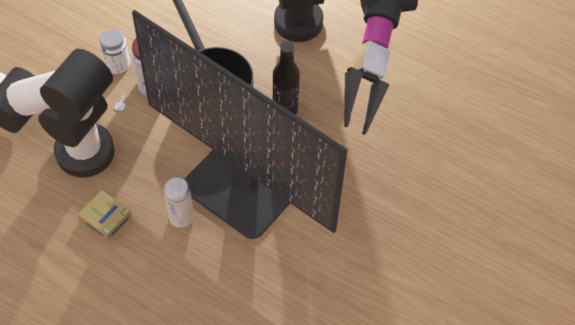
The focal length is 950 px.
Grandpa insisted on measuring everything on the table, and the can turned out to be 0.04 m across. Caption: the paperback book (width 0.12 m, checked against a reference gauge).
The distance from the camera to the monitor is 1.48 m.
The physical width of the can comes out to 0.04 m.
